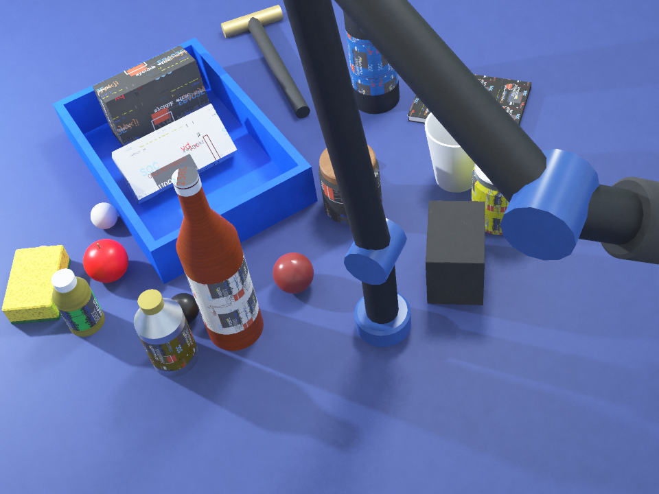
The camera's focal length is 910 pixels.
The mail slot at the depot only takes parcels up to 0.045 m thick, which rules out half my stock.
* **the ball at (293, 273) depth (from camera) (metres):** 1.225
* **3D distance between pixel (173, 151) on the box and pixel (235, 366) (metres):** 0.372
